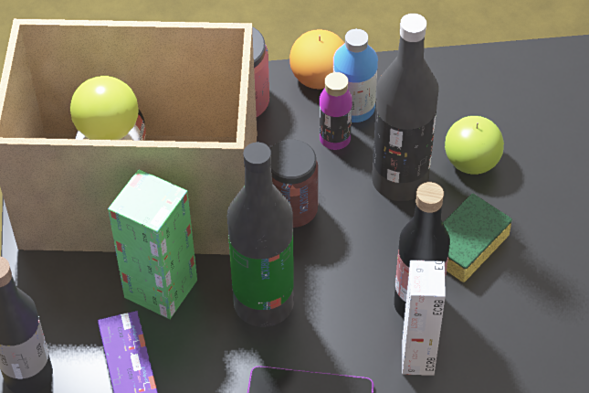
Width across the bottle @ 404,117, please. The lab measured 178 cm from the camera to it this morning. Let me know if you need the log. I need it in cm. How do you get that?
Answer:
Distance from the camera = 178.0 cm (your figure)
Opposite edges: (377, 105), (436, 109)
Size in the image = √((436 - 377)² + (109 - 105)²) = 59 px
Focal length ≈ 1440 px
Physical size = distance from the camera · size in the image / focal length = 178.0 · 59 / 1440 = 7.3 cm
